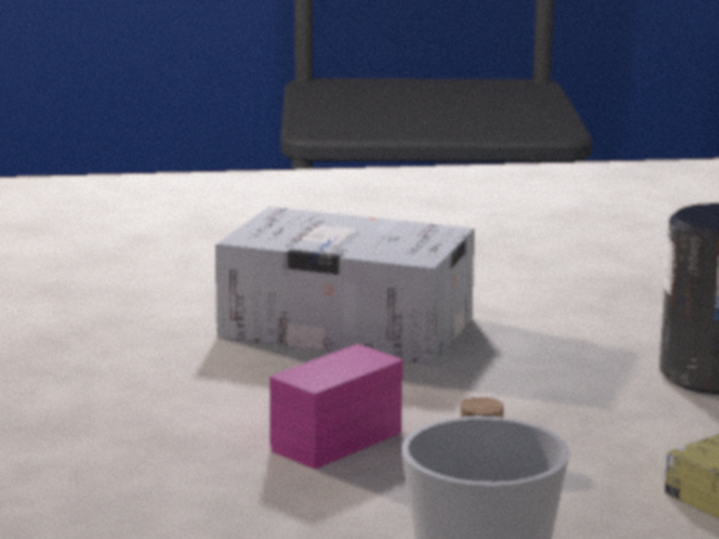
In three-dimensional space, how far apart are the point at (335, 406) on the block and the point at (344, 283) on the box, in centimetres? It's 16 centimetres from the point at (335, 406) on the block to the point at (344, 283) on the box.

16 centimetres

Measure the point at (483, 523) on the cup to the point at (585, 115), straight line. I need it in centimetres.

266.1 centimetres

